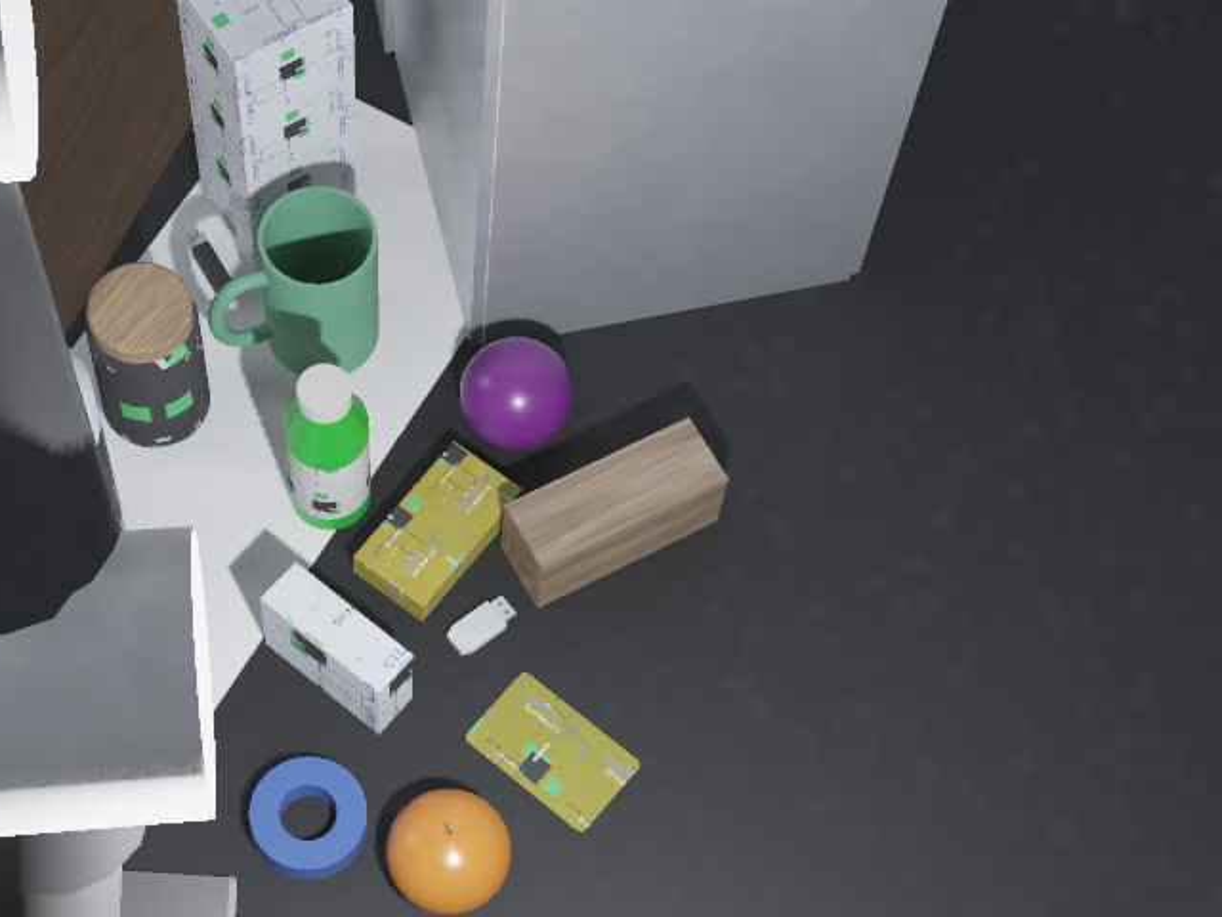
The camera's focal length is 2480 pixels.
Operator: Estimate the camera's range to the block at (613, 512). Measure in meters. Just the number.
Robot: 1.4
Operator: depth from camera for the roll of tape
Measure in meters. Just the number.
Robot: 1.37
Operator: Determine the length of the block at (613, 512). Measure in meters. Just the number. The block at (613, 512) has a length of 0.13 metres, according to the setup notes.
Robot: 0.13
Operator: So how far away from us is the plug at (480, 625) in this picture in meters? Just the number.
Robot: 1.42
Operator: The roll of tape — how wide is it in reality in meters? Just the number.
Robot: 0.06
